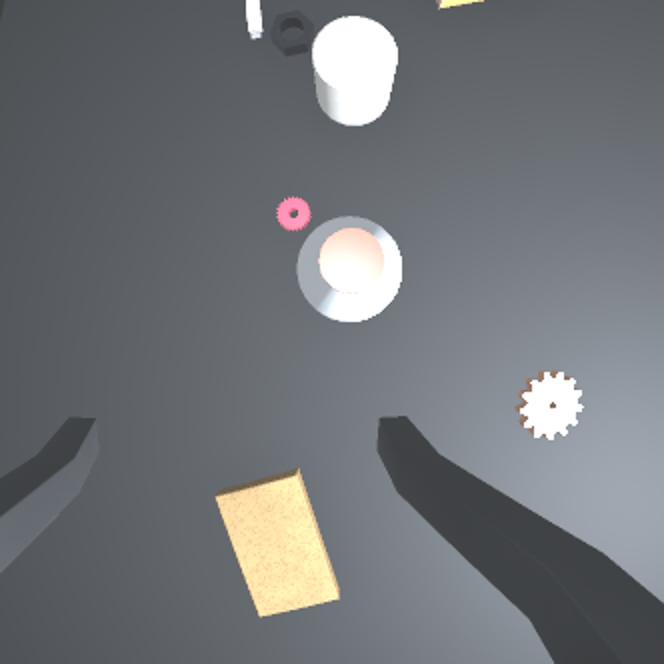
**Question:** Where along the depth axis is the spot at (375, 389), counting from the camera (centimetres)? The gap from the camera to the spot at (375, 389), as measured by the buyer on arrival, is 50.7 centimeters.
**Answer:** 50.7 centimeters

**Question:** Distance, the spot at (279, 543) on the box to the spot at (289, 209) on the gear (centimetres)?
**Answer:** 29.3 centimeters

